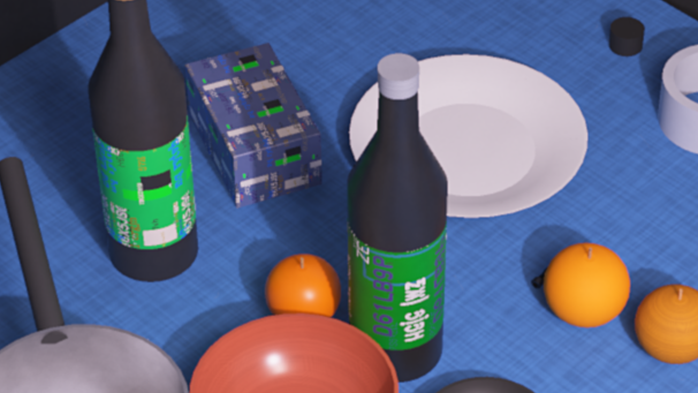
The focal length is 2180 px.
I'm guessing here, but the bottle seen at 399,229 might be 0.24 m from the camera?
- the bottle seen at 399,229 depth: 1.62 m
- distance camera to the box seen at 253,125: 1.87 m
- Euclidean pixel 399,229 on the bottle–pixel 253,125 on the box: 0.29 m
